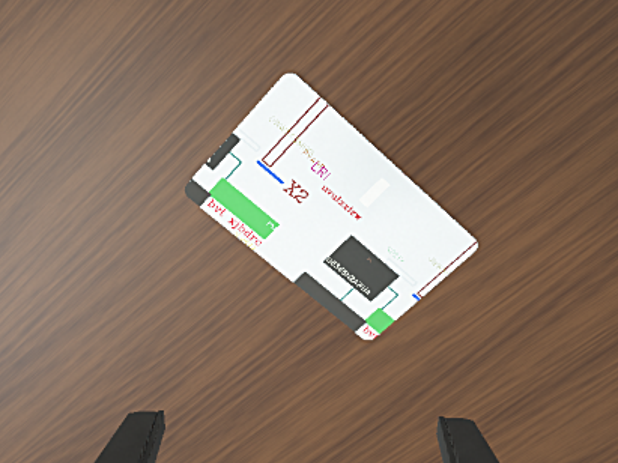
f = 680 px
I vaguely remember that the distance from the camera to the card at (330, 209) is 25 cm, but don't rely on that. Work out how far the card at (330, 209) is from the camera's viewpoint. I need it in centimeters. 22 cm
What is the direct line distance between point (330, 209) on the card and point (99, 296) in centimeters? 9 cm
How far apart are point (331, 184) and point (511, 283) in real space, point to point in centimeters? 7 cm
